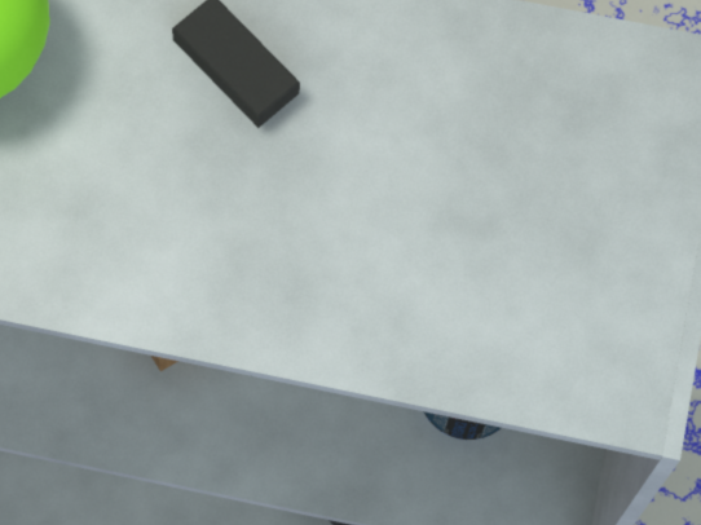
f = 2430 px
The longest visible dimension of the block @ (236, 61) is 6 centimeters.
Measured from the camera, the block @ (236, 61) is 108 centimeters away.
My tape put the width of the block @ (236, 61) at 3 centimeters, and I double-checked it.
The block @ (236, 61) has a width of 3 centimeters.
